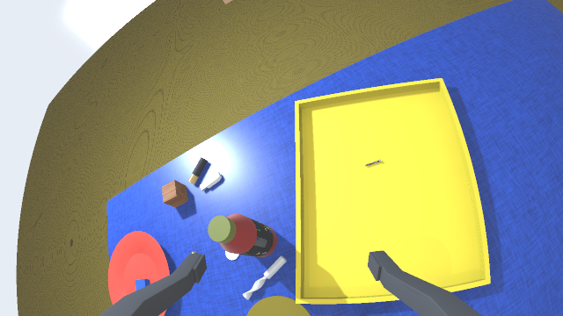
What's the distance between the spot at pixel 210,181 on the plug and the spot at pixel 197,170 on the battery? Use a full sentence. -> A straight line from the spot at pixel 210,181 on the plug to the spot at pixel 197,170 on the battery would be 3.9 cm long.
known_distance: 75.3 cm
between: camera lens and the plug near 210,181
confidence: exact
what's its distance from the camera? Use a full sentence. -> The z-distance from the camera to the plug near 210,181 is 75.3 cm.
